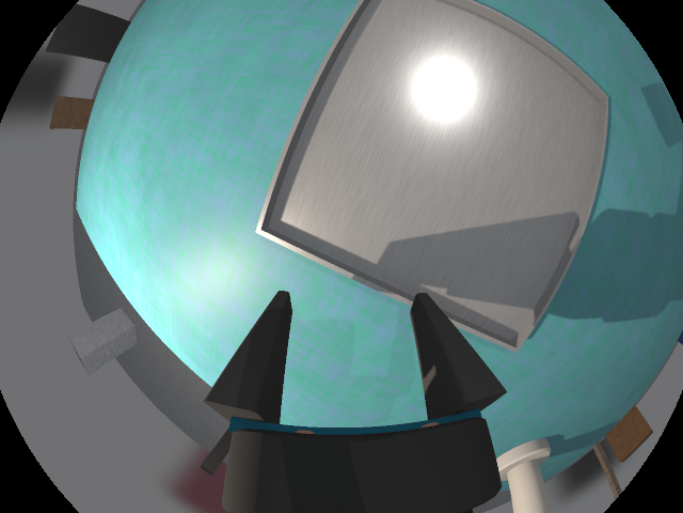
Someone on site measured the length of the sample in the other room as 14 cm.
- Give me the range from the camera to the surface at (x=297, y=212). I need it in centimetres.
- Approx. 13.5 cm.
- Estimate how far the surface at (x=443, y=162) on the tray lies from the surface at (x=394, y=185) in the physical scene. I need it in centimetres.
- Approx. 3.1 cm.
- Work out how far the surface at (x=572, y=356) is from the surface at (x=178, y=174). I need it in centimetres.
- Approx. 38.5 cm.
